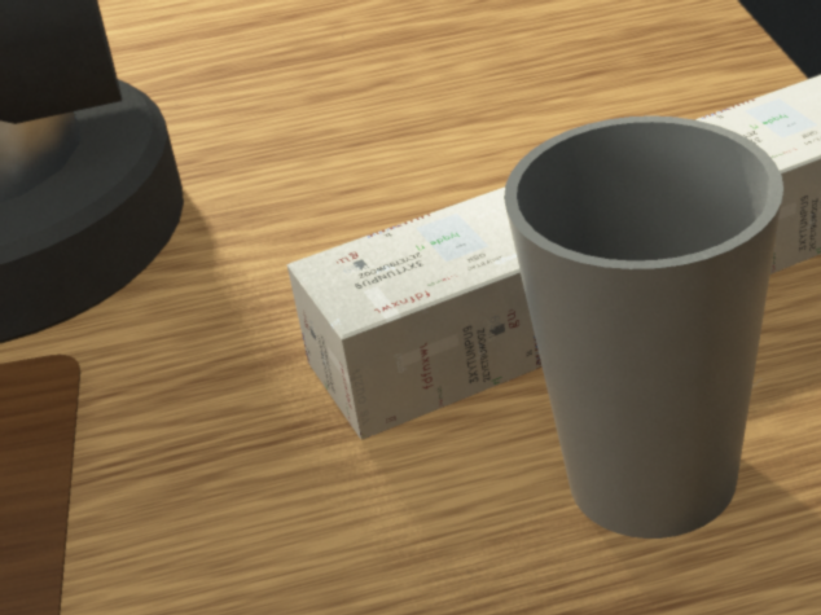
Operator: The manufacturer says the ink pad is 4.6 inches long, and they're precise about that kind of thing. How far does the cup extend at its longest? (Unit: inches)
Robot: Approximately 4.2 inches
